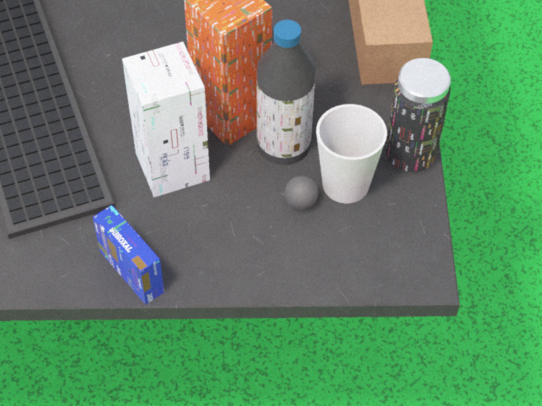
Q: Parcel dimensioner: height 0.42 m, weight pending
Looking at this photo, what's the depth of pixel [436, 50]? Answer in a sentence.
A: The distance between the lens and pixel [436, 50] is 2.46 m.
